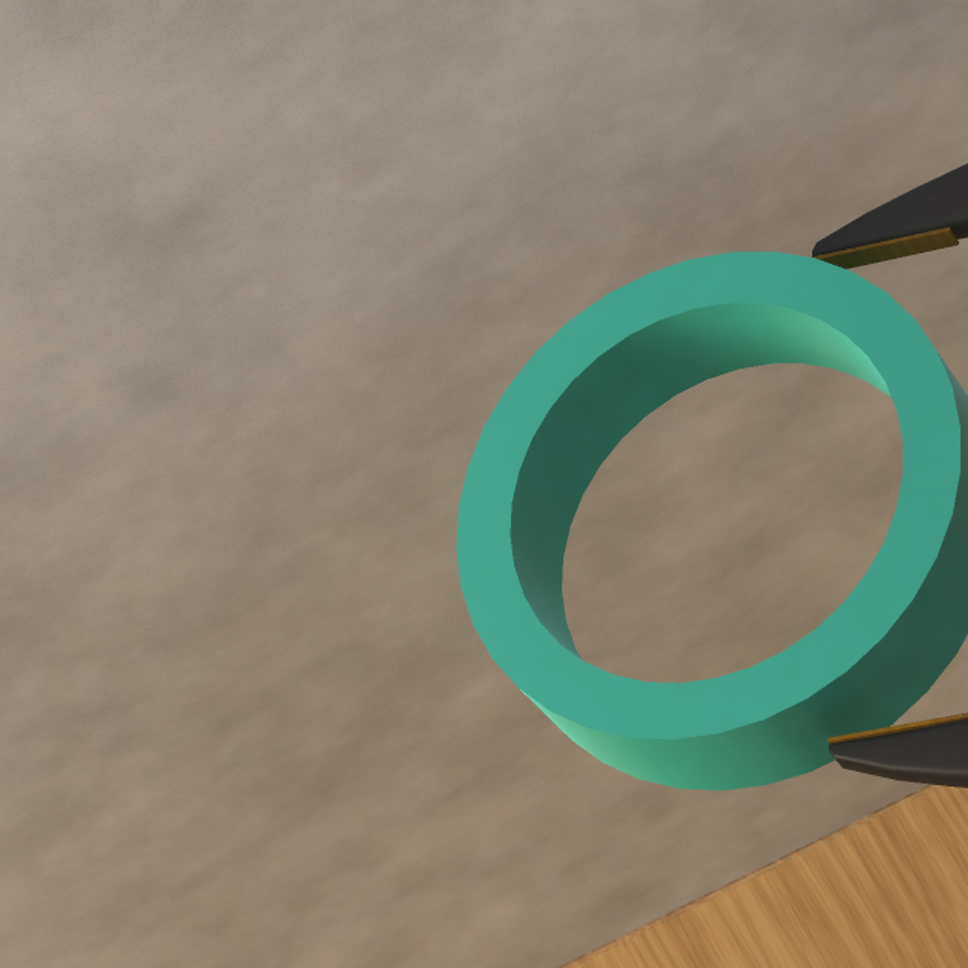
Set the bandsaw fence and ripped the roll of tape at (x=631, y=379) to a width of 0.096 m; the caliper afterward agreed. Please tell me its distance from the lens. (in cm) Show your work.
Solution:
True size ~ 9.6 cm (as stated)
Opposite edges: (543, 710), (922, 331)
Apparent size = sqrt((922 - 543)**2 + (710 - 331)**2) = 536 px
Focal length ~ 4130 px
Depth = focal length * true size / apparent size = 4130 * 9.6 / 536 = 74.0 cm
